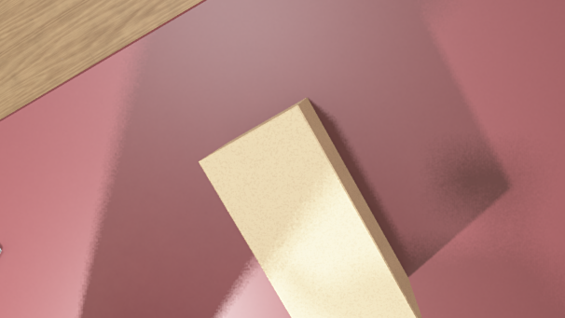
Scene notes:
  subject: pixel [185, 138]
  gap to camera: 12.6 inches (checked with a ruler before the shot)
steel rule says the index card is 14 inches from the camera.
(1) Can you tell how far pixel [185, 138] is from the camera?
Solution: 12.6 inches.
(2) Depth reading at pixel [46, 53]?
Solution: 44 inches.
